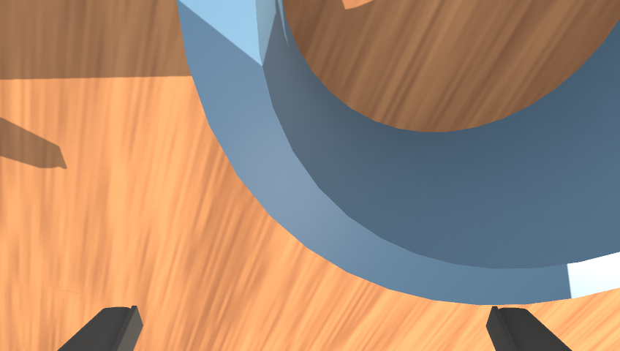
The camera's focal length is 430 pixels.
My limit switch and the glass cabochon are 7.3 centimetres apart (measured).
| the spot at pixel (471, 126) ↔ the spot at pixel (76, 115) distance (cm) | 9.8 |
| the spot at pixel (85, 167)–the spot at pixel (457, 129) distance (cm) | 9.7 |
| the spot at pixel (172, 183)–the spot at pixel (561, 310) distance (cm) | 13.3 |
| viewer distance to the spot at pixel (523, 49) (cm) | 9.7 |
